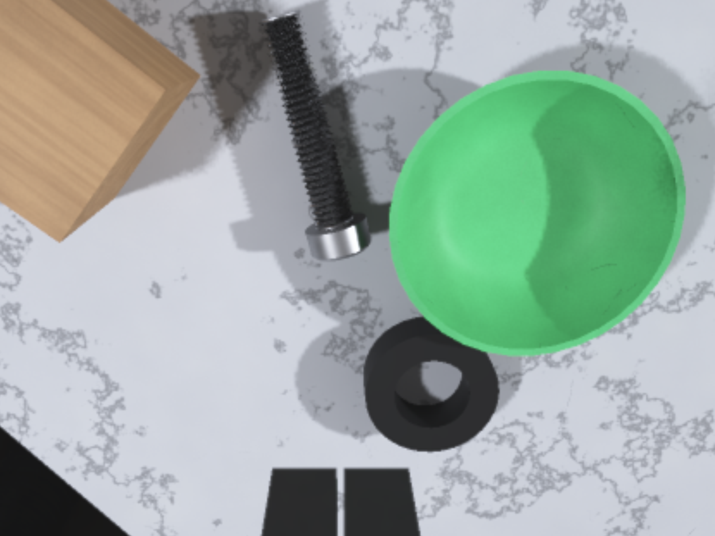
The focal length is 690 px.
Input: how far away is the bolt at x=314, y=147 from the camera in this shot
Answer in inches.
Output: 10.2 inches.
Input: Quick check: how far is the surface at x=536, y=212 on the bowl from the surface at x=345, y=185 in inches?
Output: 3.1 inches.
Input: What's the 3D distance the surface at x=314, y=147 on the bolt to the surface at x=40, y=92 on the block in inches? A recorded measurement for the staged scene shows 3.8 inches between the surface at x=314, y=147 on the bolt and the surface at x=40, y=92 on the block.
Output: 3.8 inches.
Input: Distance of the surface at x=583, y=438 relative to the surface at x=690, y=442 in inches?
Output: 2 inches.
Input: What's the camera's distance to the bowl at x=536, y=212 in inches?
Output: 11.4 inches.
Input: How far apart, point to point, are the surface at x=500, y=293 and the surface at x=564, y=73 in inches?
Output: 3.6 inches.
